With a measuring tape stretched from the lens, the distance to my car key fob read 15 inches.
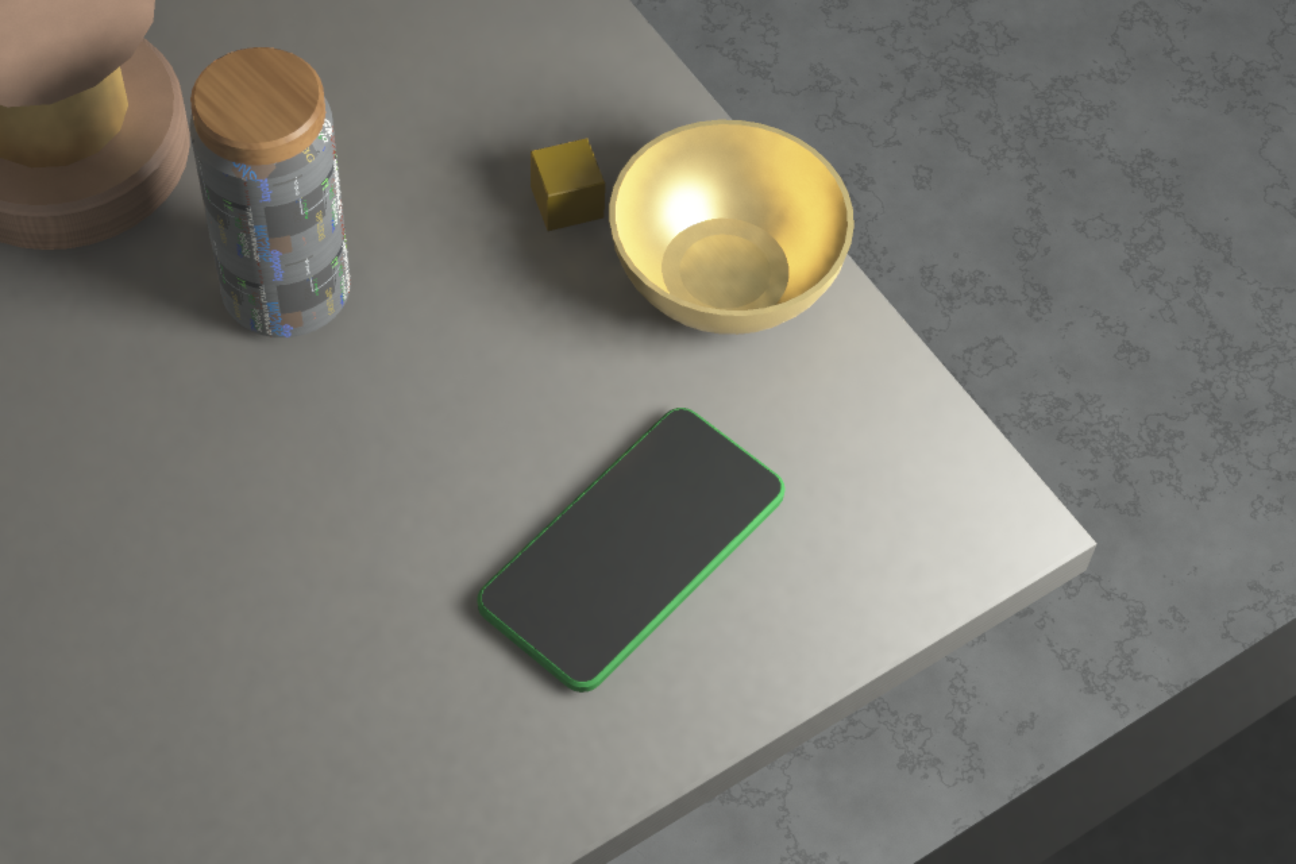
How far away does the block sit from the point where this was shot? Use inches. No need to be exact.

Its depth is about 47 inches.

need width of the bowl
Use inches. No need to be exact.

Around 5 inches, I'd say.

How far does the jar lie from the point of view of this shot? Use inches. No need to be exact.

Looks like 42 inches.

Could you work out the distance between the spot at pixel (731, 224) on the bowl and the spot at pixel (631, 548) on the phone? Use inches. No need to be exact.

I get 8 inches.

